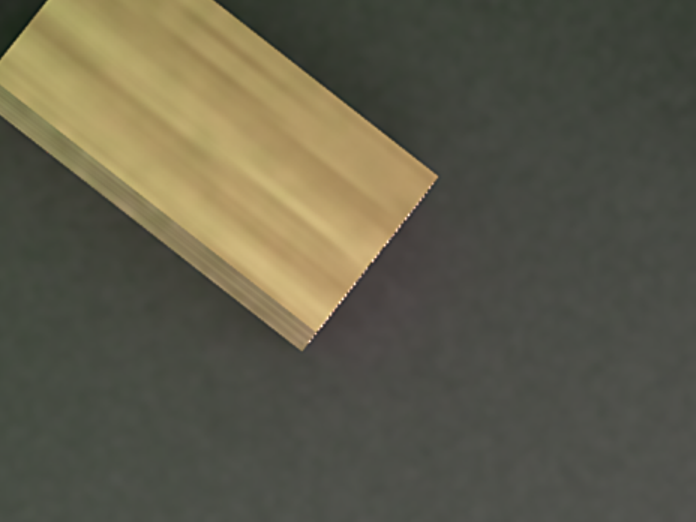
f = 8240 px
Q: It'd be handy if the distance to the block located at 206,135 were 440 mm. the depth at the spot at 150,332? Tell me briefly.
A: Estimated at 1152 mm.
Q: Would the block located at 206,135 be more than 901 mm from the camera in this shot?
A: Yes.
